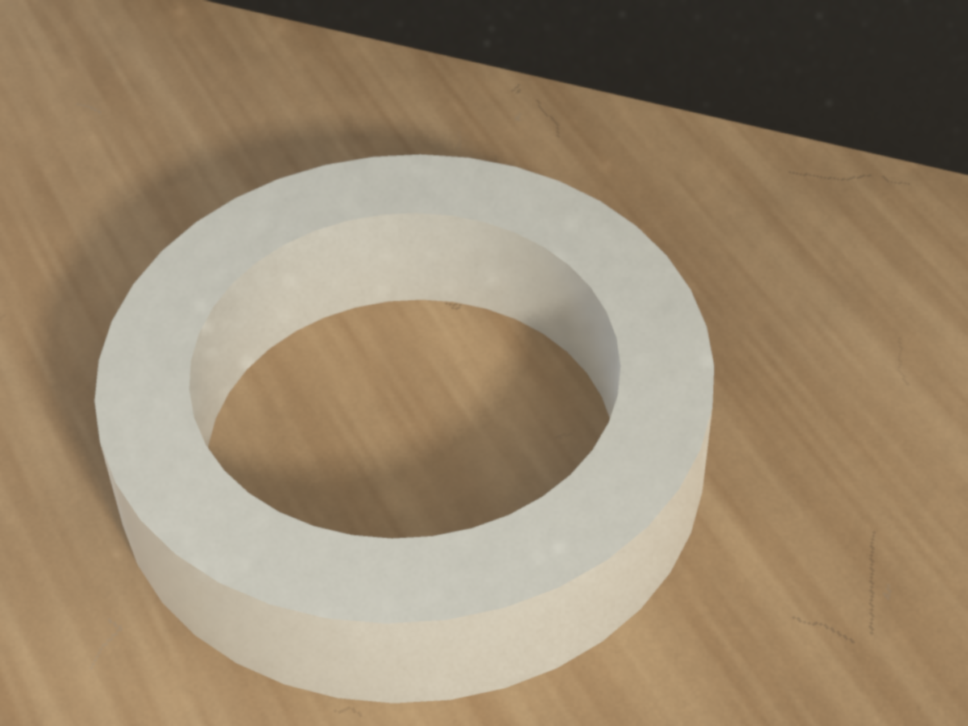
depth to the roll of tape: 294 millimetres
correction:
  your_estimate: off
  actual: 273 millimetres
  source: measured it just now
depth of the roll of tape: 273 millimetres
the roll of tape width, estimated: 98 millimetres
